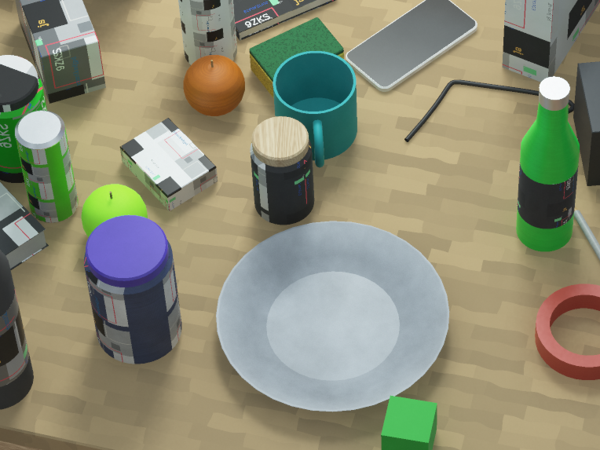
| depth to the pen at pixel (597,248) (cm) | 254 |
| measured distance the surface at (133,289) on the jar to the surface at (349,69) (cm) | 40 |
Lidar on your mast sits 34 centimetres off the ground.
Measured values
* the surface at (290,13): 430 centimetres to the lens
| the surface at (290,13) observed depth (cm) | 430 |
